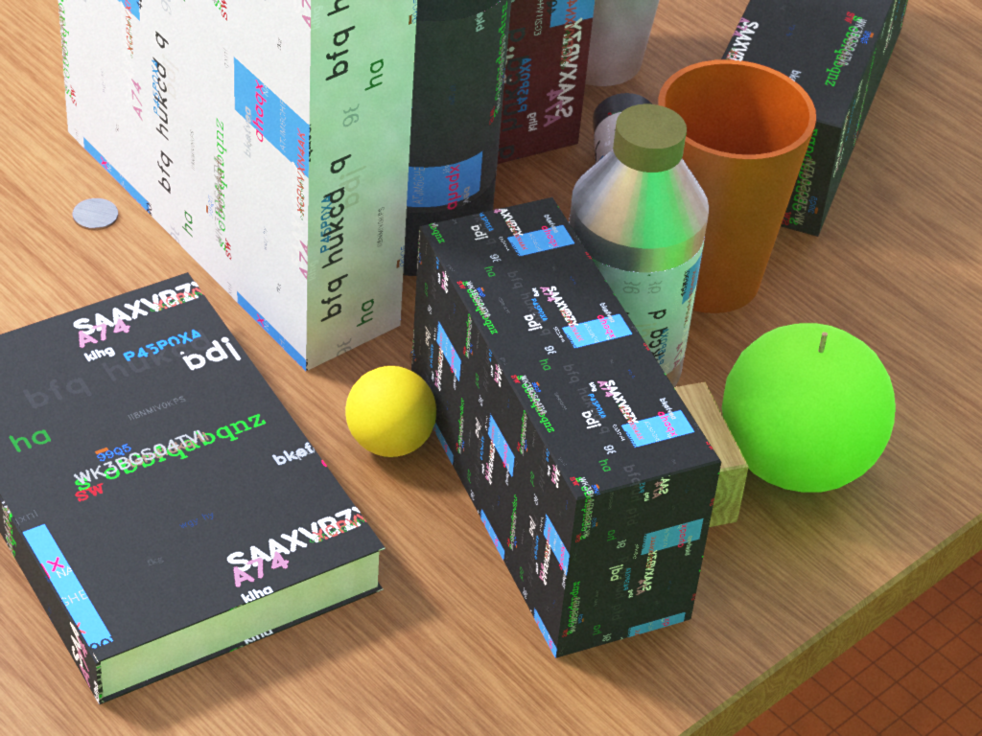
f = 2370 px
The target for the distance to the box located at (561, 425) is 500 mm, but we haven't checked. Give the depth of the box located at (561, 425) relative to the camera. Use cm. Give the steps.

Real span ~ 19.5 cm
Edges: (456, 218), (672, 624)
Span in the image = sqrt((672 - 456)**2 + (624 - 218)**2) = 460 px
Depth = focal length * real span / span in the image = 2370 * 19.5 / 460 = 100.5 cm
